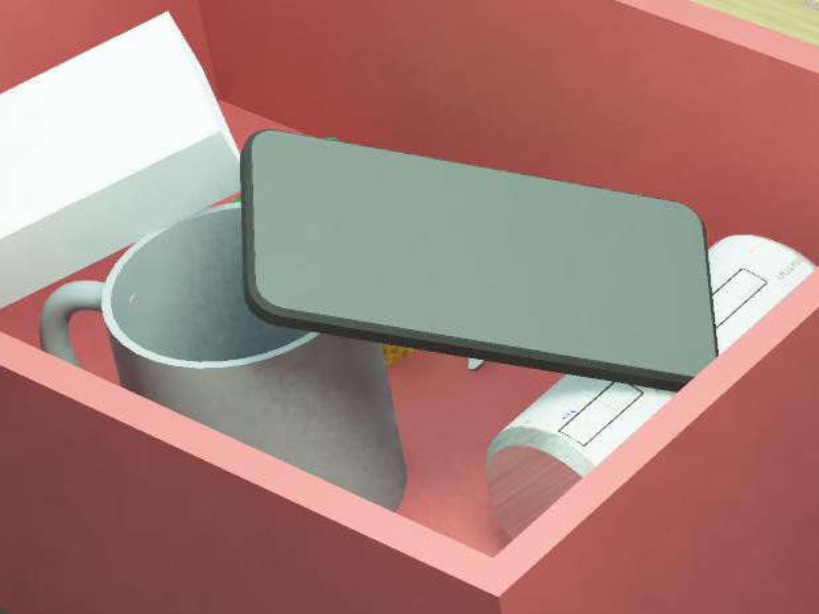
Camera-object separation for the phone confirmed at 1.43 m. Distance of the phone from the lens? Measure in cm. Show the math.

Distance = 143.0 cm (from the question)
So the depth is 143.0 cm.
